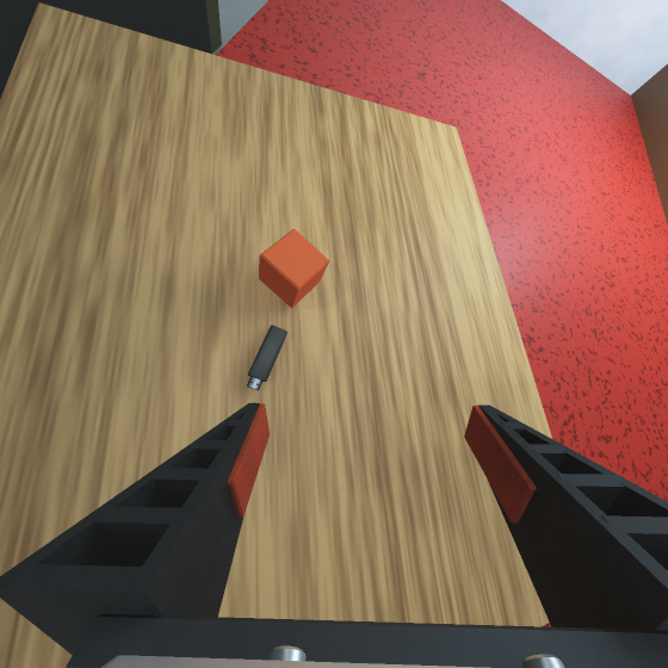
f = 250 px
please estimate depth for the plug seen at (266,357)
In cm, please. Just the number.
17.1
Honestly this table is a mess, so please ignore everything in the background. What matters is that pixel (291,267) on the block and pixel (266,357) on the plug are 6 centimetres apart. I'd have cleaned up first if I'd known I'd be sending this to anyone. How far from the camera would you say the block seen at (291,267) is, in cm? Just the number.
16.1
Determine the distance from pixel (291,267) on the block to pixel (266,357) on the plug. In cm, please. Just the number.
6
